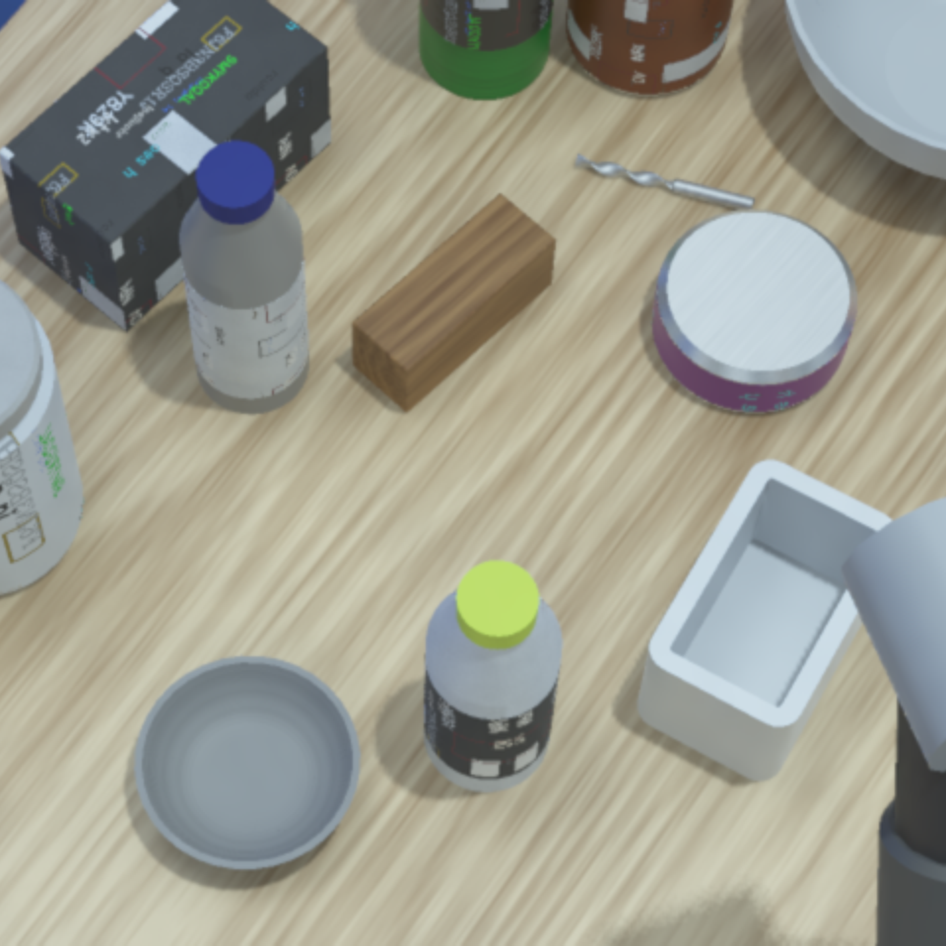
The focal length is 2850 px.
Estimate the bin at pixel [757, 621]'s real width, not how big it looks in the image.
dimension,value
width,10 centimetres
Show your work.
Actual size ≈ 10.0 cm (your figure)
No estimate is needed, so the answer is 10.0 cm.
